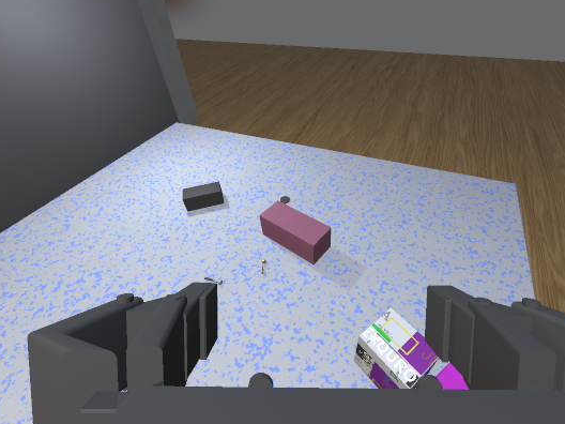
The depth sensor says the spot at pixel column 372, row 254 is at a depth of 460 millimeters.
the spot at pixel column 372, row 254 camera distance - 460 millimeters
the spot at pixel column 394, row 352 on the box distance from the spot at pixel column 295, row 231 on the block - 218 millimeters
